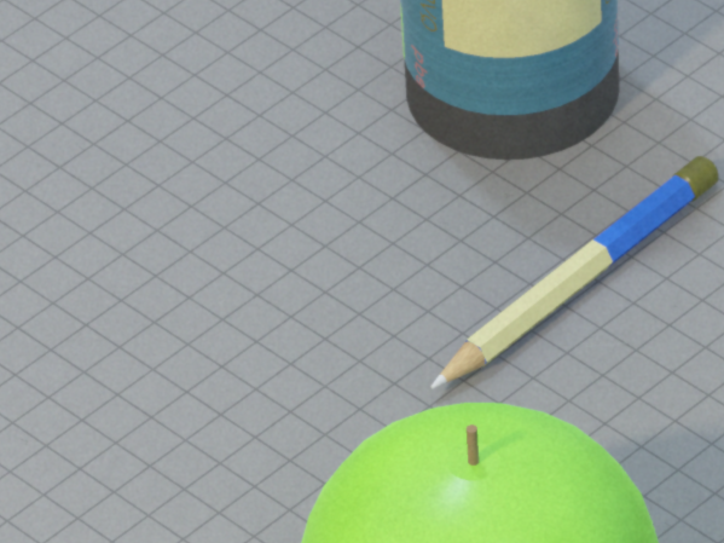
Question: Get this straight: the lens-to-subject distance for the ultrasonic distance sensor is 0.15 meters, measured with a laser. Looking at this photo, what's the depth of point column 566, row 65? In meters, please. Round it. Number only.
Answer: 1.5

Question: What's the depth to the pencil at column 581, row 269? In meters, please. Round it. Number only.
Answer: 1.5

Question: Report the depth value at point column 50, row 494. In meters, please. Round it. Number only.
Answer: 1.5

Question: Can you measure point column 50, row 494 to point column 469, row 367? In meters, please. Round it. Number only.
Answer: 0.1

